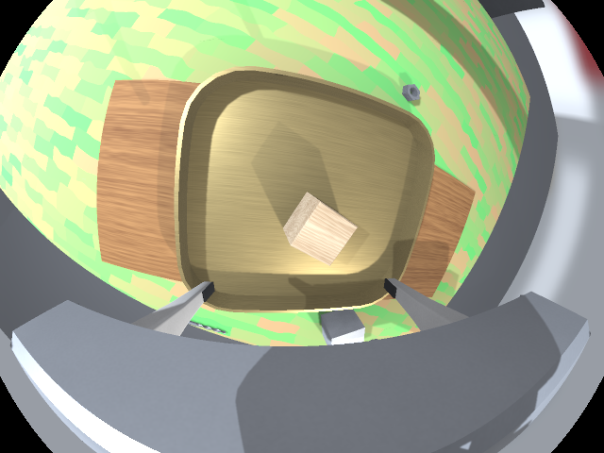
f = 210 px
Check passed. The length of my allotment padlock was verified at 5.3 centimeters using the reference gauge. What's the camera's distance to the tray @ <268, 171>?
About 18.6 centimeters
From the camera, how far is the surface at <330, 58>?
About 16.3 centimeters
